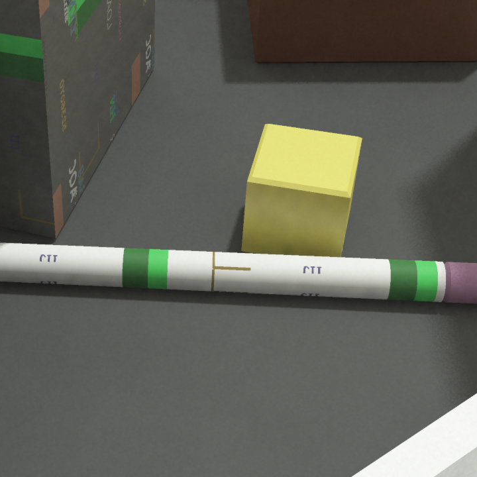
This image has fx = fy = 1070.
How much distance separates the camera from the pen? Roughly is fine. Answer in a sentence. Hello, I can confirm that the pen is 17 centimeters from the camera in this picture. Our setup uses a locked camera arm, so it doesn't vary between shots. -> The camera is 17 centimeters from the pen.
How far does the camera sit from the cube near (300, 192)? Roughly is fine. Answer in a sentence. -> It's 17 centimeters away.
